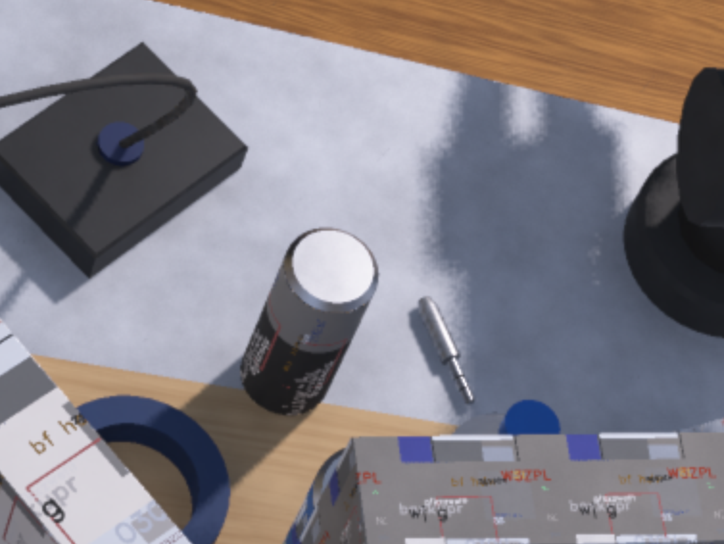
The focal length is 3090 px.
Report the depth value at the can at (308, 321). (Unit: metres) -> 1.68
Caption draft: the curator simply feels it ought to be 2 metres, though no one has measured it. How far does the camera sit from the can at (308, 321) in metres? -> 1.68
